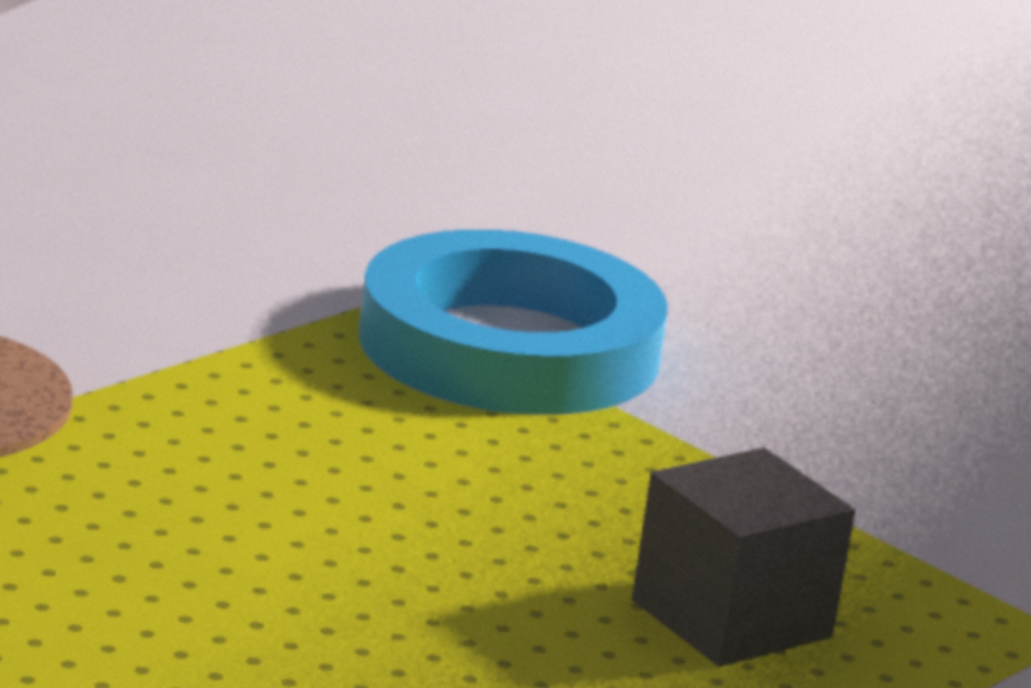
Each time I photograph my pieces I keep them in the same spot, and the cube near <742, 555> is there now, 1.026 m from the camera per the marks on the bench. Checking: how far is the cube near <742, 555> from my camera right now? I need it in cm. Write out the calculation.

Depth = 102.6 cm, as given
There's nothing to calculate: the depth is 102.6 cm.
